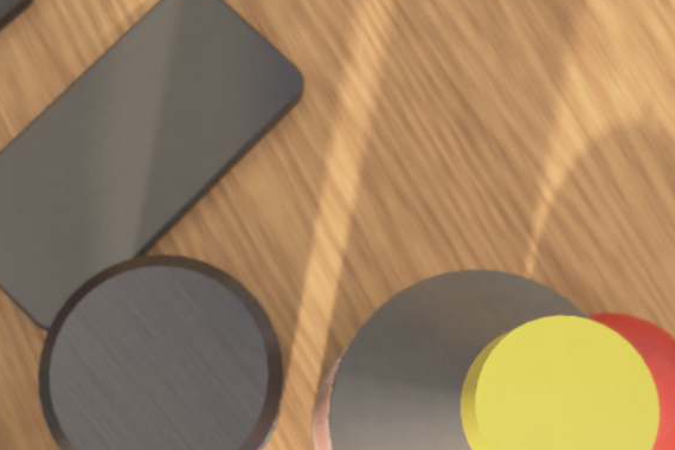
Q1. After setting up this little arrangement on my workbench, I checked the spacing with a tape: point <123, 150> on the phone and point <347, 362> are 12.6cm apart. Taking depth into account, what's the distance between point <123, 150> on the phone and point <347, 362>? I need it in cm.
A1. 12.6cm

